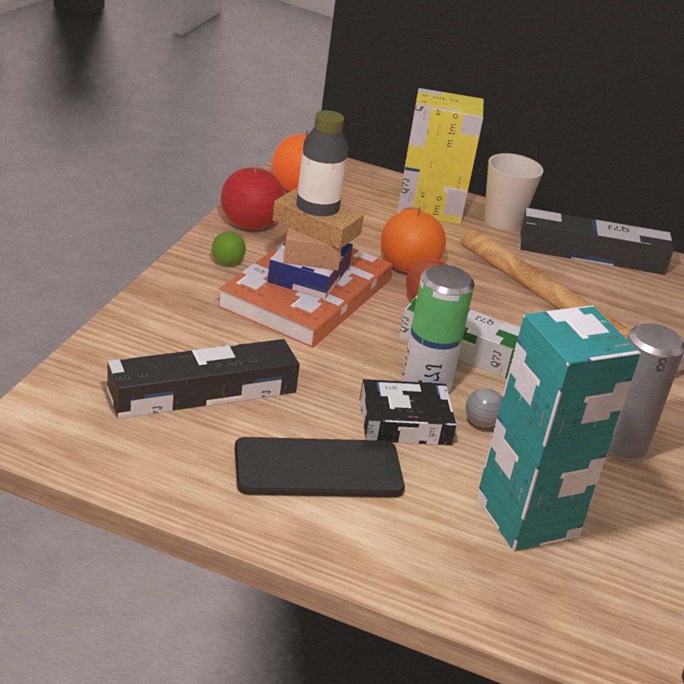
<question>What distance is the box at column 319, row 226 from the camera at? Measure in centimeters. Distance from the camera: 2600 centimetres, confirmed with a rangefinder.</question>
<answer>Roughly 124.8 centimetres. The 2600 centimetres figure must have the wrong number or unit.</answer>
